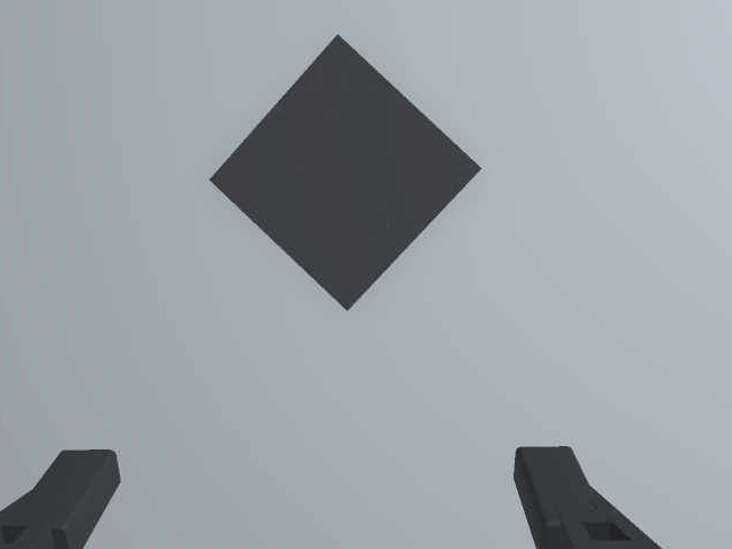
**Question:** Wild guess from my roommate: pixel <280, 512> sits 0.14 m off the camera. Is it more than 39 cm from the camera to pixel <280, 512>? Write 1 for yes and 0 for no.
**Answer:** 0

